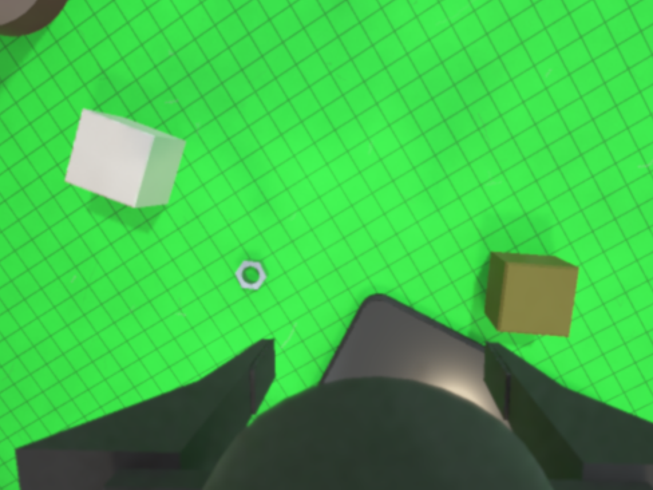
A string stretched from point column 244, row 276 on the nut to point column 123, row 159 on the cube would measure 7.2 centimetres.
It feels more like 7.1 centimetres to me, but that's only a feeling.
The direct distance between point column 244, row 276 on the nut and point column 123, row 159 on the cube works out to 7.2 centimetres.
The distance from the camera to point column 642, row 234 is 20.4 centimetres.
